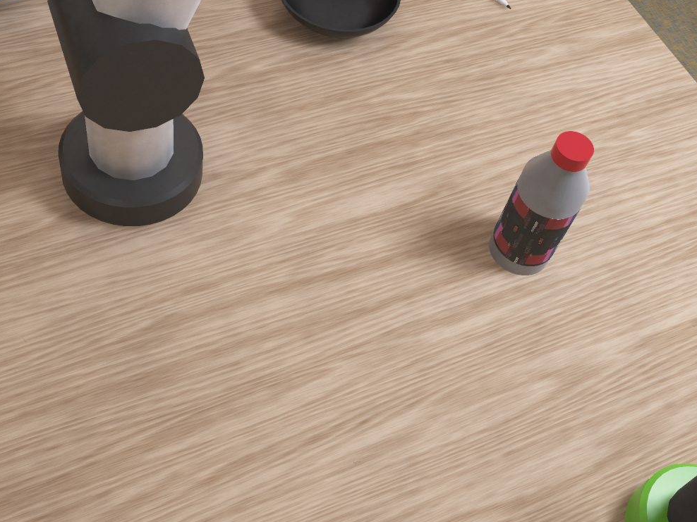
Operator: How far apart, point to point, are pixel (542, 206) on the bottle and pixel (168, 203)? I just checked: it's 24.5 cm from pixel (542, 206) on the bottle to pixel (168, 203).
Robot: It's 24.5 cm.
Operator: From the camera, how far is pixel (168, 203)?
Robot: It's 63.3 cm away.
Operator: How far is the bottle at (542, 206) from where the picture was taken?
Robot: 60.6 cm.
